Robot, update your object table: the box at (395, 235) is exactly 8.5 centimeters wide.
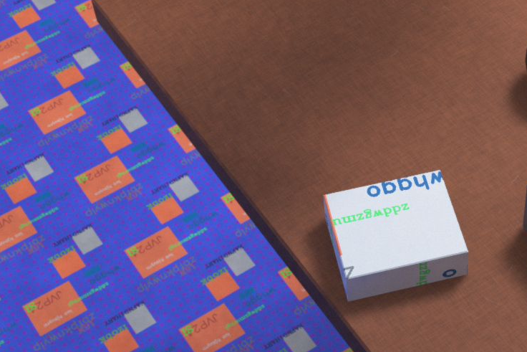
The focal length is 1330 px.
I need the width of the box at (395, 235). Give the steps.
Actual size = 8.5 cm, as given
So the width is 8.5 cm.
